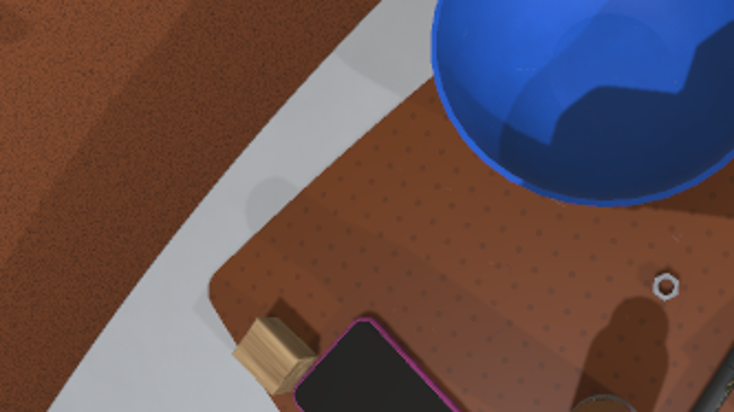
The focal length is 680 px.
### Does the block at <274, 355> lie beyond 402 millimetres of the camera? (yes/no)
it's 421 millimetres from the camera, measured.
yes

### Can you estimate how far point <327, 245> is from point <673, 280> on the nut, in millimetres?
The straight-line distance between point <673, 280> on the nut and point <327, 245> is 219 millimetres.

